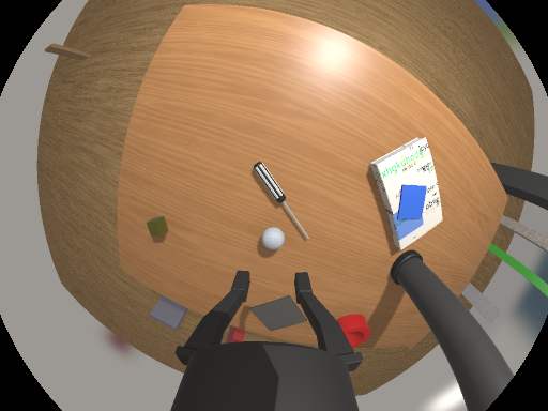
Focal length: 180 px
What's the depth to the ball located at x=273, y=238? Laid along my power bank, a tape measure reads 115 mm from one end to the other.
293 mm
